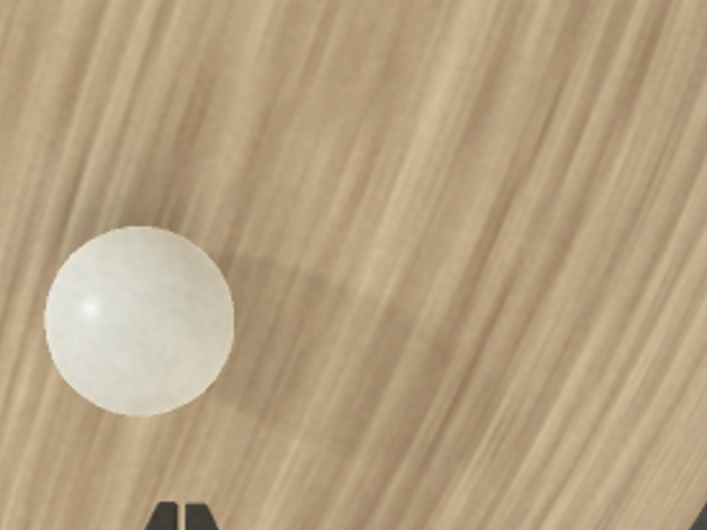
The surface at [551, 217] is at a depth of 23.9 centimeters.
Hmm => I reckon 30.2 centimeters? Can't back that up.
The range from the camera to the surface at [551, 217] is 23.9 centimeters.
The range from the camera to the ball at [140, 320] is 17.9 centimeters.
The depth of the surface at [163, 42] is 20.2 centimeters.
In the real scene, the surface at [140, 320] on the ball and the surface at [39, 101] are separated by 6.6 centimeters, point to point.
